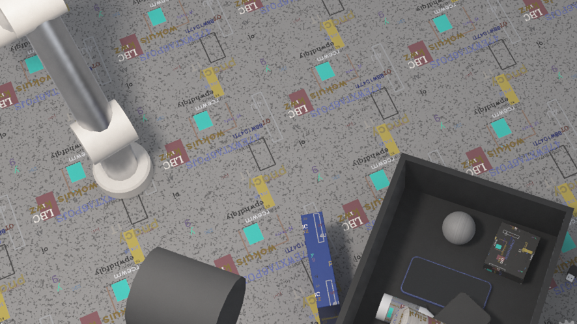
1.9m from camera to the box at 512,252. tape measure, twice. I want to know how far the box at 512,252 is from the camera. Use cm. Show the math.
Distance ~ 190.0 cm (your figure)
So the depth is 190.0 cm.
